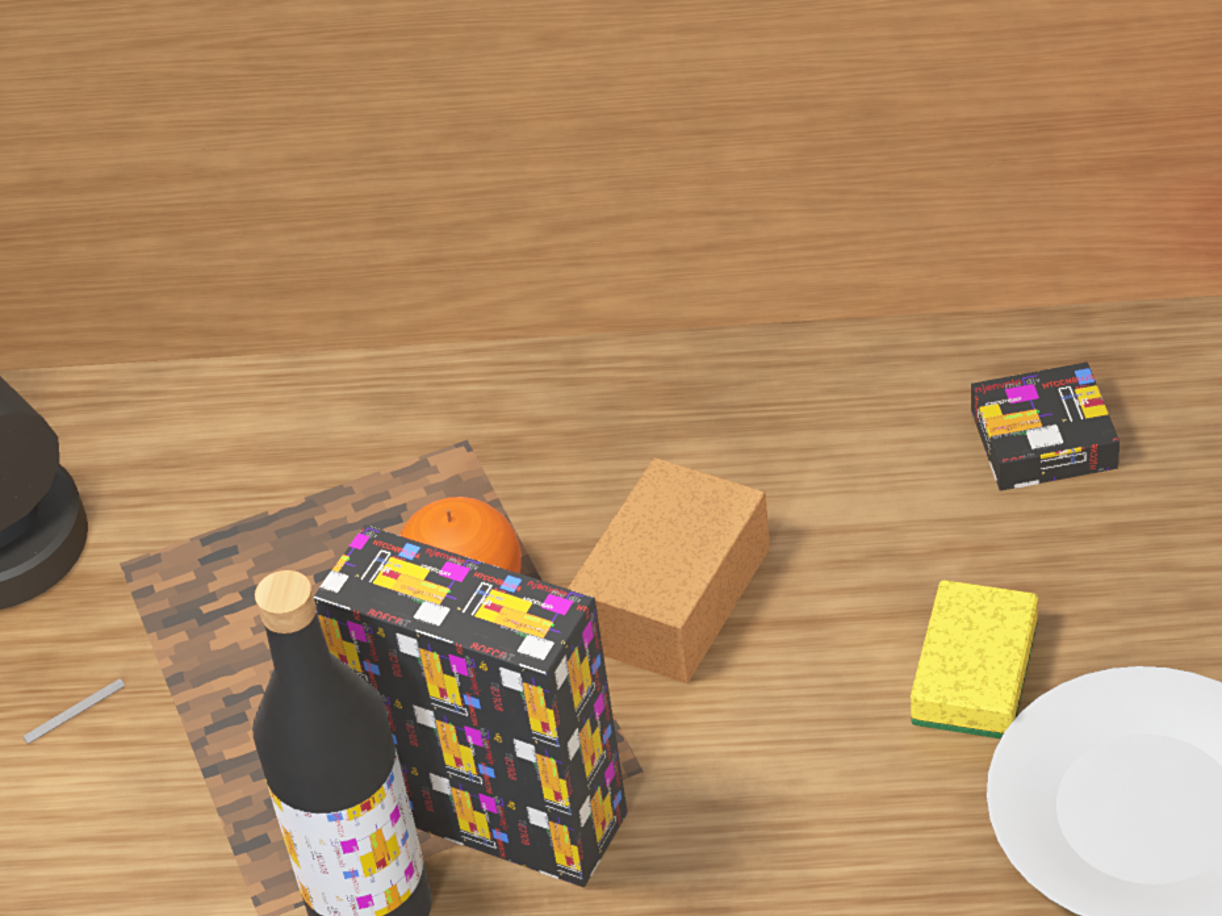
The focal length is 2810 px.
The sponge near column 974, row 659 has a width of 0.07m.
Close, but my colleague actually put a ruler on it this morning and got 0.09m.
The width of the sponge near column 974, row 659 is 0.09m.
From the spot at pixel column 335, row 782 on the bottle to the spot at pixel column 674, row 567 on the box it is 0.44m.
